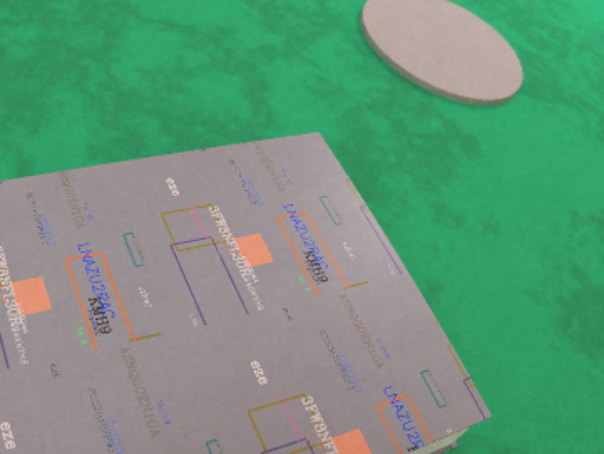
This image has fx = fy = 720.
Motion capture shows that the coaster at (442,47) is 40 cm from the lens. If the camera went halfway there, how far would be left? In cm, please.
20 cm

